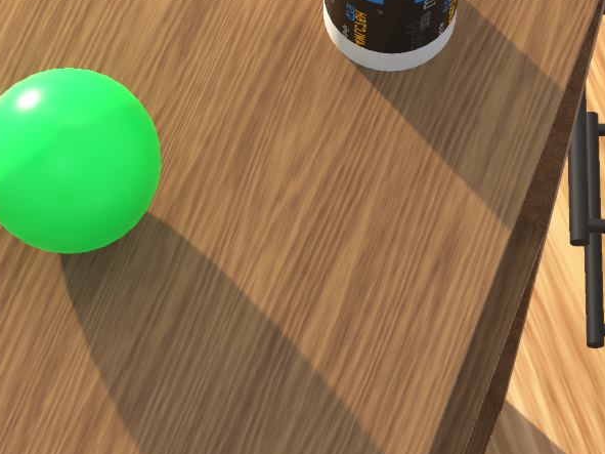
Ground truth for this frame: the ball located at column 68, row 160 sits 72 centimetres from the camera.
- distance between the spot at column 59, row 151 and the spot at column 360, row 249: 11.1 centimetres
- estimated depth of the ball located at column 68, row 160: 72 centimetres
